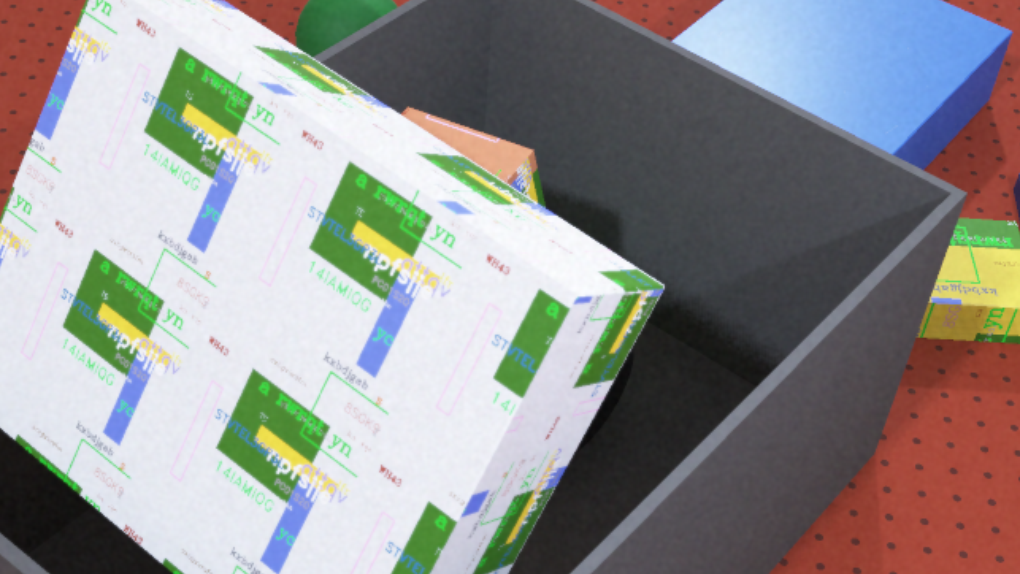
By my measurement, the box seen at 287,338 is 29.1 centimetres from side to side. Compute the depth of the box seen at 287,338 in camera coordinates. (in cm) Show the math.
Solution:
Real size = 29.1 cm (given)
Endpoints: (13, 184), (535, 521)
Size in the image = √((535 − 13)² + (521 − 184)²) = 621 px
Focal length ≈ 1550 px
Depth = focal length × real size / size in the image = 1550 × 29.1 / 621 = 72.6 cm
